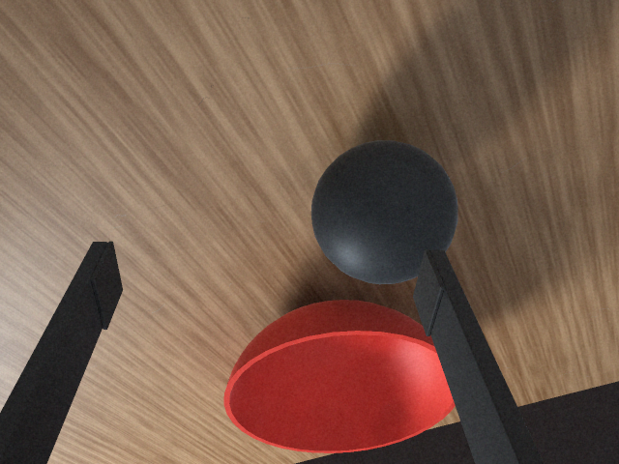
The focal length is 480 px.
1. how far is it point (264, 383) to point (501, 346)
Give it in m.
0.15 meters
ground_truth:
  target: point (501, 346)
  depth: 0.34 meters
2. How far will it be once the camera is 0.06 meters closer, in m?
0.28 meters
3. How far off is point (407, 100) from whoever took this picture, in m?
0.21 meters
